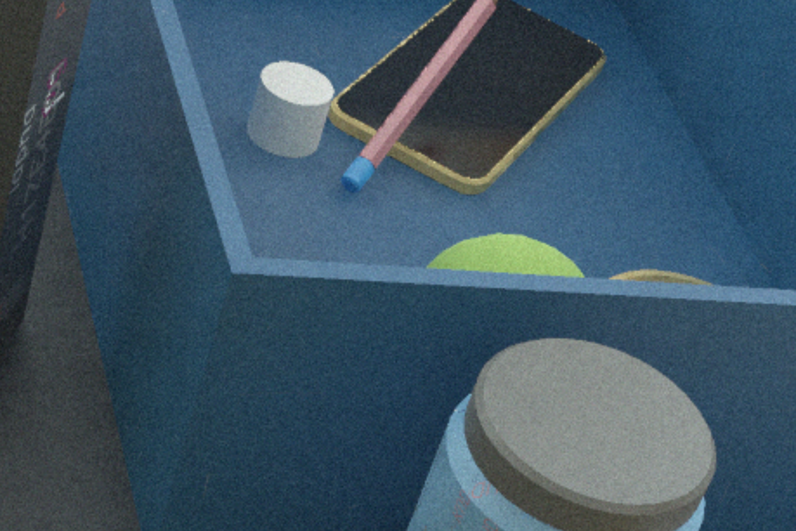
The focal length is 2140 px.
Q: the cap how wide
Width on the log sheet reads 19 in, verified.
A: About 1.1 in, going by the photo. Is 19 in a typo?
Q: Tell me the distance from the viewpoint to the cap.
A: 33.1 in
